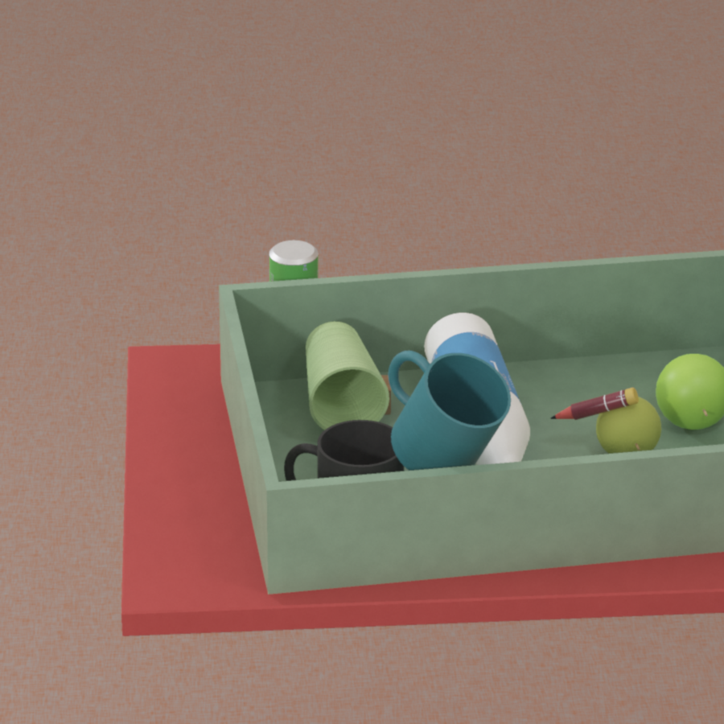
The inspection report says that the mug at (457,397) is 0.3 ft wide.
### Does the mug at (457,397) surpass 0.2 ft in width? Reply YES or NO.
YES

